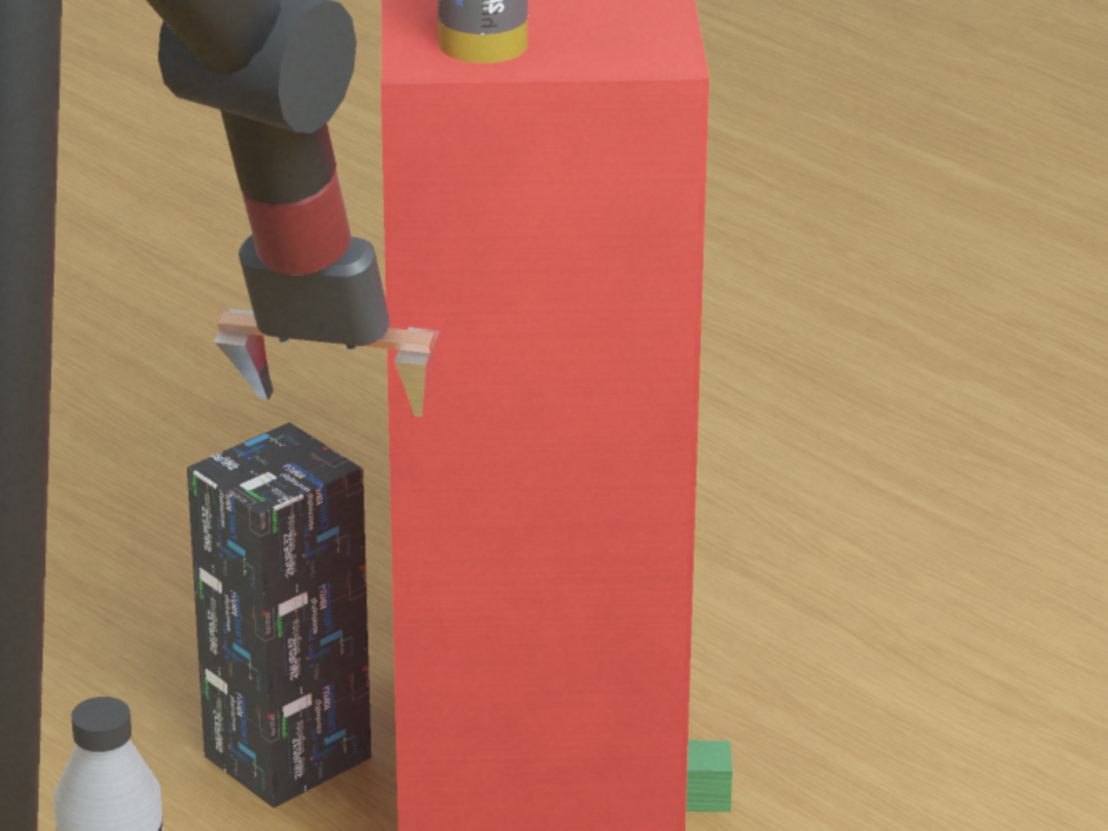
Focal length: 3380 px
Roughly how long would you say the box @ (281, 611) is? 0.21 meters
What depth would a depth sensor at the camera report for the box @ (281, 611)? 1.86 meters
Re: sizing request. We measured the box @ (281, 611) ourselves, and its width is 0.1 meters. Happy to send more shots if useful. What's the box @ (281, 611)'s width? 0.1 meters
